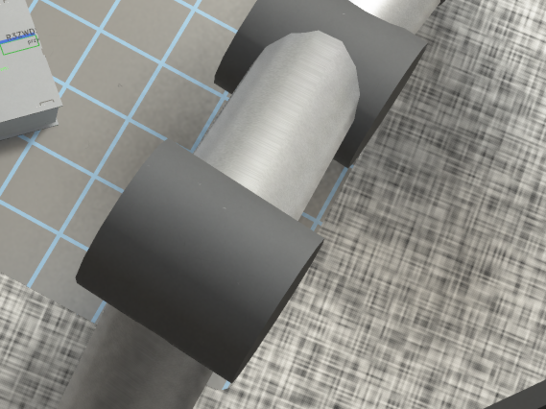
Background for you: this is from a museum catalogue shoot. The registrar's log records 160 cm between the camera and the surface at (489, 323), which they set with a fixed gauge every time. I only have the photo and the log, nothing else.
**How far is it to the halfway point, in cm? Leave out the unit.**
80

